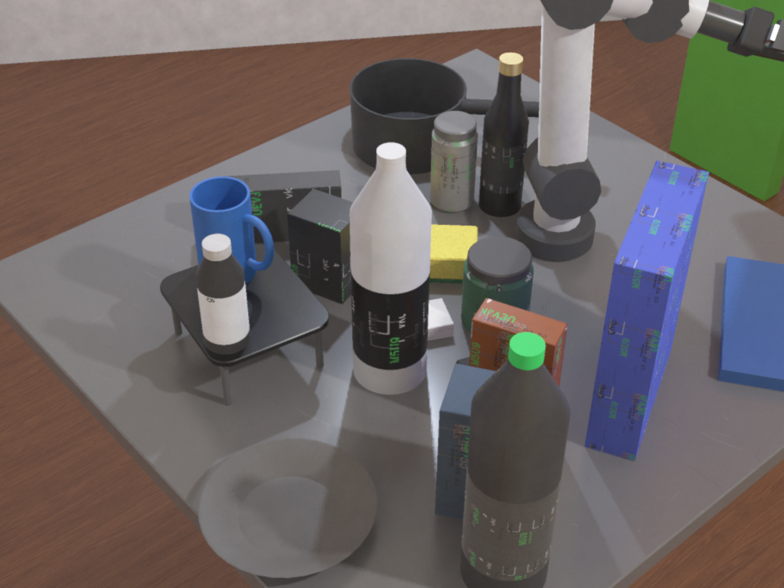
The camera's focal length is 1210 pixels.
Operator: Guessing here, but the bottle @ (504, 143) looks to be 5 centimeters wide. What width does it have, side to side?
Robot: Around 6 centimeters
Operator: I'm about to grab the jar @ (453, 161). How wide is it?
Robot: Around 6 centimeters
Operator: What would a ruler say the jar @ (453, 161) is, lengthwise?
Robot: Around 14 centimeters
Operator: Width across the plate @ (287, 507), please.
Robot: Around 18 centimeters
